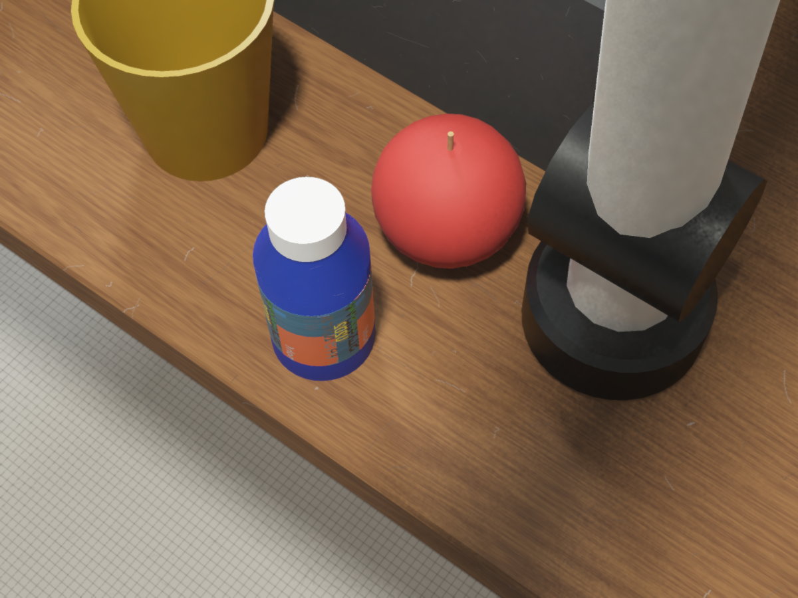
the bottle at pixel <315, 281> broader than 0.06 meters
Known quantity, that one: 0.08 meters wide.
Yep.
